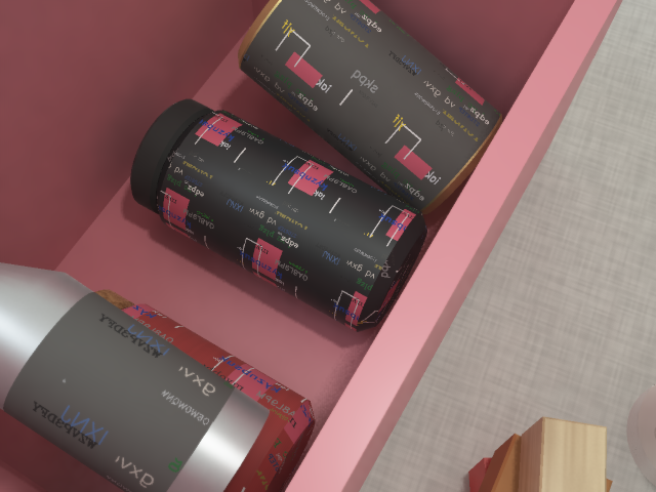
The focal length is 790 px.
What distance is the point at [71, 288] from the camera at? 270 mm
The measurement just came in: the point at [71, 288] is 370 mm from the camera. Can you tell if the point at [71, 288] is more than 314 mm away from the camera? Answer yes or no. Yes
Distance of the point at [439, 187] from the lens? 507 mm
